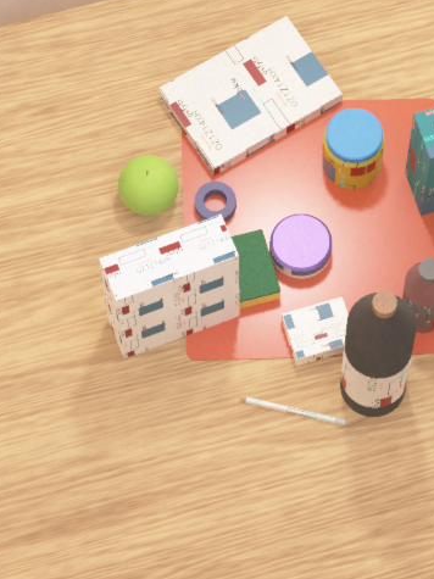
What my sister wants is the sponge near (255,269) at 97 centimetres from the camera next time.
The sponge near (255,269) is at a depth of 332 centimetres.
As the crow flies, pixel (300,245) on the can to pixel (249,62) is 29 centimetres.
